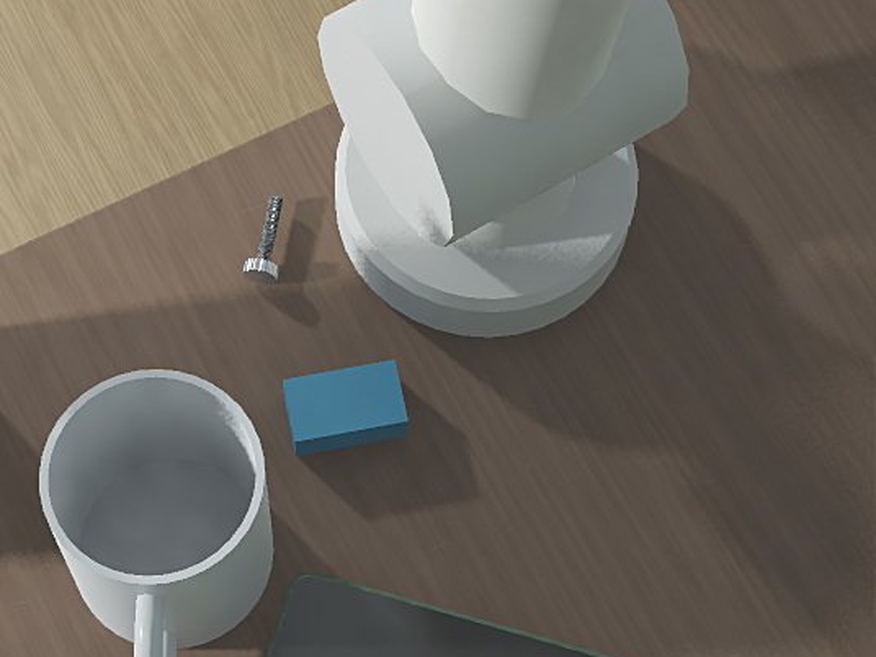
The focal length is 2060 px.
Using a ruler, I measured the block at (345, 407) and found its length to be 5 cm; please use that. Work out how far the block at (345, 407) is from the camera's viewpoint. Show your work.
True size = 5.0 cm (given)
Edge pixels: (290, 417), (402, 397)
Size in pixels = √((402 - 290)² + (417 - 397)²) = 114 px
Depth = focal length × true size / size in pixels = 2060 × 5.0 / 114 = 90.4 cm
